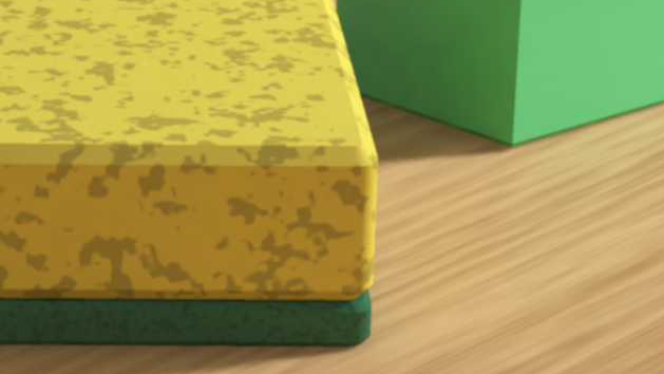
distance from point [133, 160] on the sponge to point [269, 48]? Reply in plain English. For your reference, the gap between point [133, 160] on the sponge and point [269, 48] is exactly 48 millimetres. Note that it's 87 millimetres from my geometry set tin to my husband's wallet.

I get 48 millimetres.

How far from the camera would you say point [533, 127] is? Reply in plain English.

Depth: 421 millimetres.

